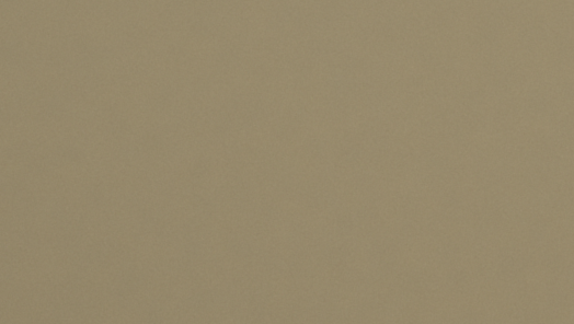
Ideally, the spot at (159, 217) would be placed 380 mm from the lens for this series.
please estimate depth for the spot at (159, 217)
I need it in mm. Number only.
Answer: 307
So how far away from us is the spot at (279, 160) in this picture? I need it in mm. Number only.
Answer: 315
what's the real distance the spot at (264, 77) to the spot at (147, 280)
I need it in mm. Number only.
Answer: 47
